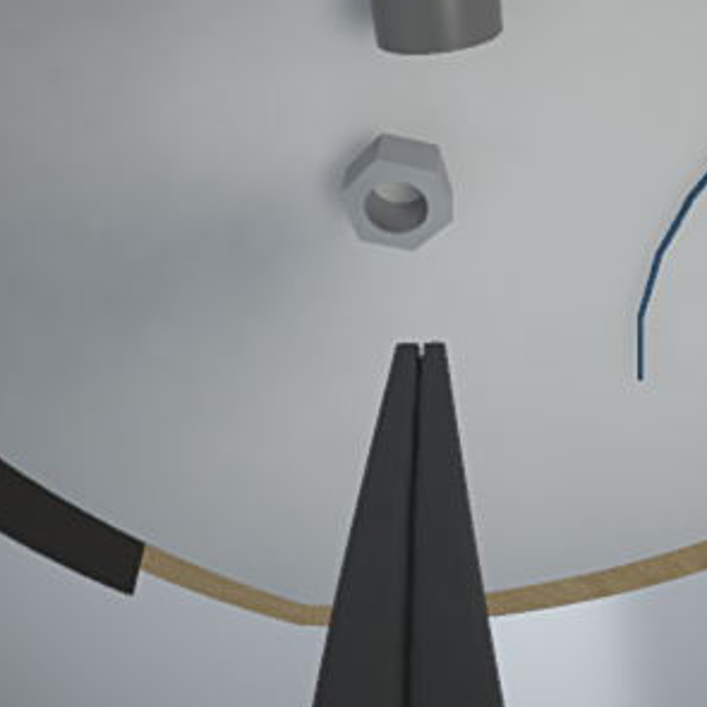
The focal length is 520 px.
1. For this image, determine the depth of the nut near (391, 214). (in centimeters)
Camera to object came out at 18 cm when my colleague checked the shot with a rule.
18
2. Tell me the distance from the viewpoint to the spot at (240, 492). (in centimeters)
43.6
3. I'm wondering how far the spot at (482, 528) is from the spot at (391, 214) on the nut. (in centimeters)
35.8
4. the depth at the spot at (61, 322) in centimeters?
28.2
